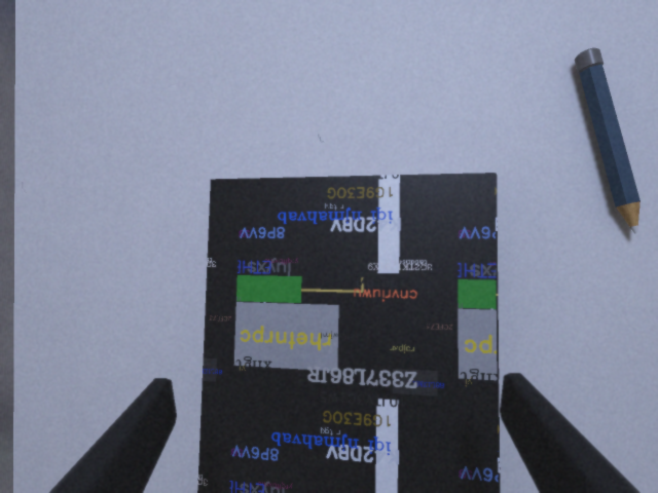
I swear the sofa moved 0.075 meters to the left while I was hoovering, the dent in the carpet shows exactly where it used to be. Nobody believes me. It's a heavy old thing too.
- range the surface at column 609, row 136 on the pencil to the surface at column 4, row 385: 1.318 meters.
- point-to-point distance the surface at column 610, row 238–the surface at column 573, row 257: 0.018 meters.
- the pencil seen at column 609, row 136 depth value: 0.186 meters.
